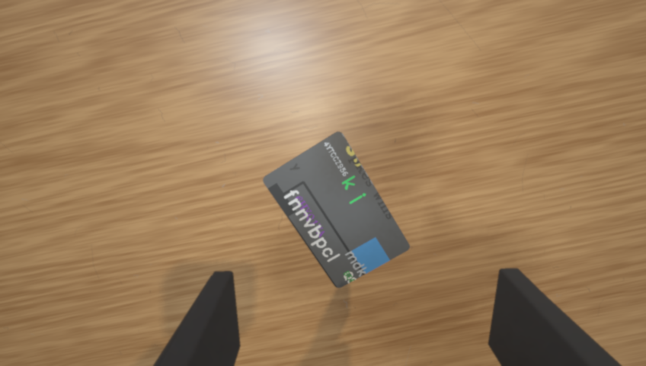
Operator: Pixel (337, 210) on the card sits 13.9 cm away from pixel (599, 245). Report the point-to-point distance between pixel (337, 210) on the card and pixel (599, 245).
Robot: 13.9 cm
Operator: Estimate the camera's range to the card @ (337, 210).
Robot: 17.3 cm
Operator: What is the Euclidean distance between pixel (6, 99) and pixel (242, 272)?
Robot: 13.5 cm
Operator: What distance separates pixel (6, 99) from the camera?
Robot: 15.7 cm
